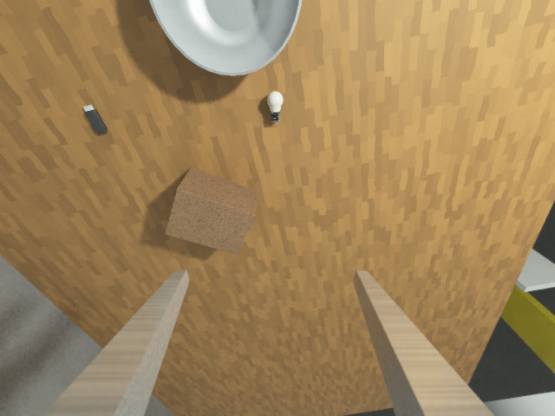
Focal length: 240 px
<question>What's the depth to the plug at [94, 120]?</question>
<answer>35.2 centimeters.</answer>
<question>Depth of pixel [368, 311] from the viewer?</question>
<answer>8.4 centimeters.</answer>
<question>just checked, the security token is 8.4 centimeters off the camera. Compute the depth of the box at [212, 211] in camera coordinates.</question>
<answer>35.7 centimeters.</answer>
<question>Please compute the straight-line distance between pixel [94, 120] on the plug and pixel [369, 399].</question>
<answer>122.1 centimeters.</answer>
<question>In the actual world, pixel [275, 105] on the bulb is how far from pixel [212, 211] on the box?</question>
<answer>17.9 centimeters.</answer>
